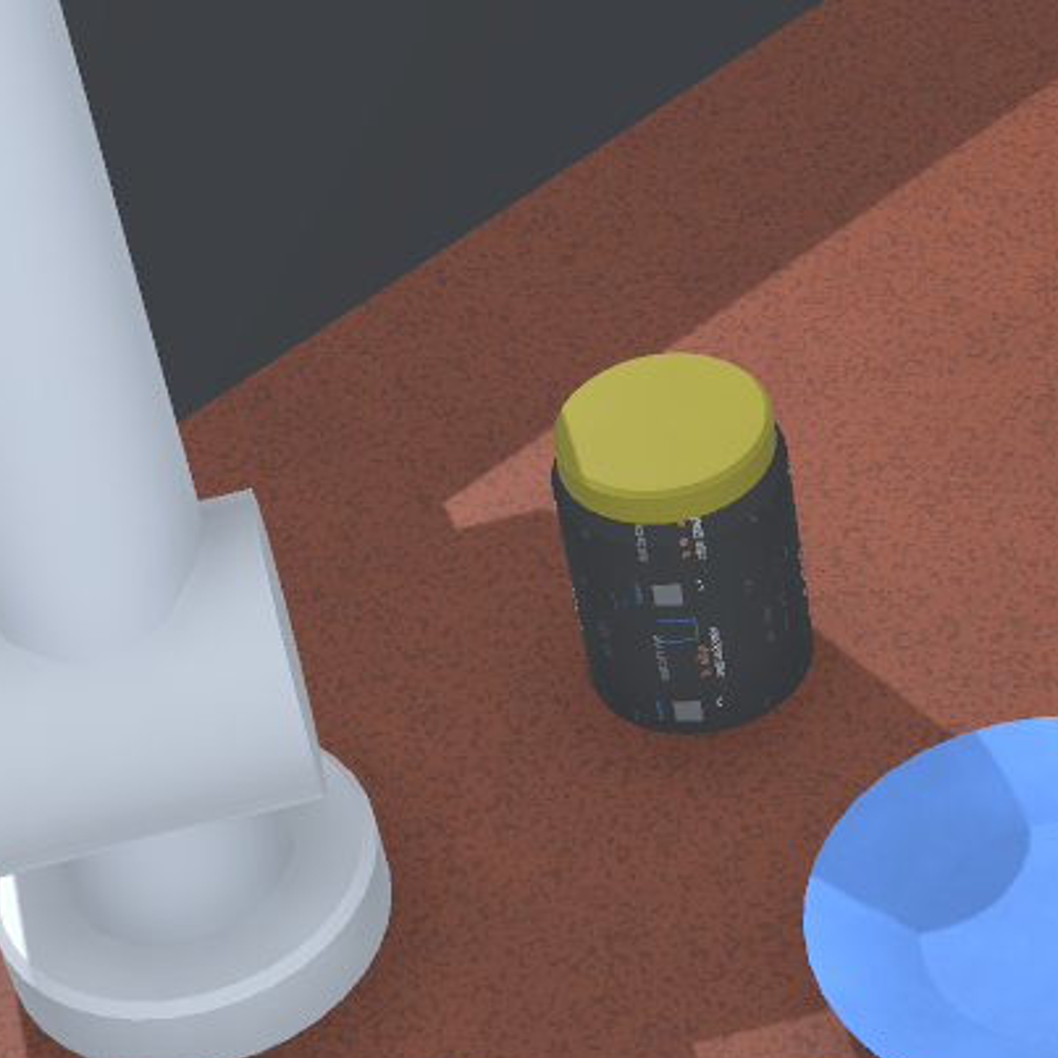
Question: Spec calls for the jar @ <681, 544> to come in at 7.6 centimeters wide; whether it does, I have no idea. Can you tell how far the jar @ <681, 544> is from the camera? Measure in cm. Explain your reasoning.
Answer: Physical size ≈ 7.9 cm
Edges: (567, 562), (797, 524)
Size in the image = √((797 - 567)² + (562 - 524)²) = 233 px
Focal length ≈ 3500 px
Depth = focal length × physical size / size in the image = 3500 × 7.9 / 233 = 118.7 cm
